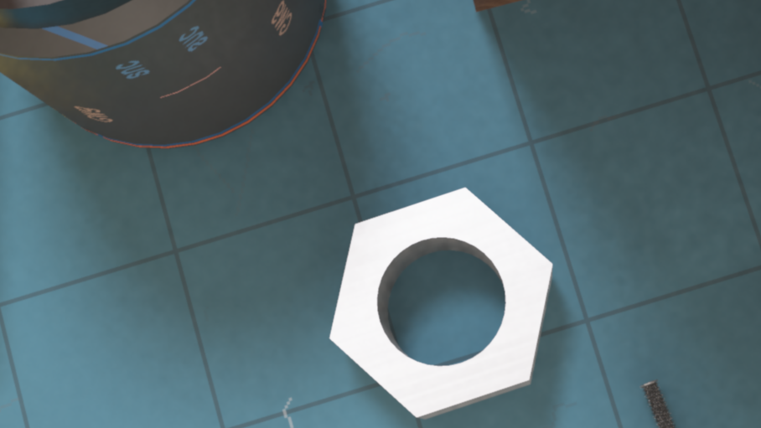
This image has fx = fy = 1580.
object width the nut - 1.5 in
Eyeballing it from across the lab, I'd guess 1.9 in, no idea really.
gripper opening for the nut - 1.5 in
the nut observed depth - 11.8 in
